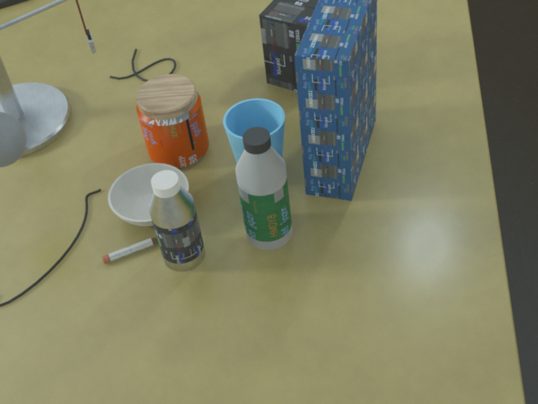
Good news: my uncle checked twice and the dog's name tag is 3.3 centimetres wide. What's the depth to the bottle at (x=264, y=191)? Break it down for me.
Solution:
Actual span ≈ 5.5 cm
Opposite edges: (238, 191), (287, 185)
Span in the image = √((287 − 238)² + (191 − 185)²) = 49 px
Focal length ≈ 800 px
Depth = focal length × actual span / span in the image = 800 × 5.5 / 49 = 89.8 cm
